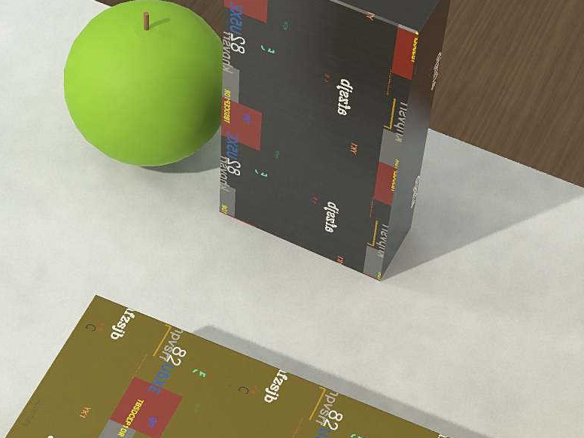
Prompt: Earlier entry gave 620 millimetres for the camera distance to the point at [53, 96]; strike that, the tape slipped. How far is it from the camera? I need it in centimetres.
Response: 85 centimetres

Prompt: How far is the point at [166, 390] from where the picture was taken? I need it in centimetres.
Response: 67.5 centimetres

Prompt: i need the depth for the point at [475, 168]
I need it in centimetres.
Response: 83.4 centimetres

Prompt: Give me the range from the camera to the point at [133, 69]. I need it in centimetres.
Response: 76.9 centimetres

